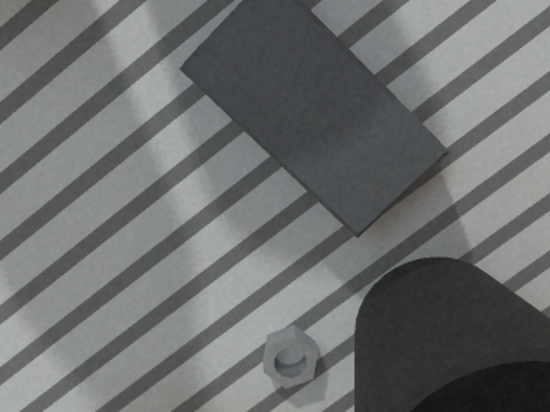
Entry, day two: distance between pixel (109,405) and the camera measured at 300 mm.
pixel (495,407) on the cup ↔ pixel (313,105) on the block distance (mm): 138
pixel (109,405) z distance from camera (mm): 300
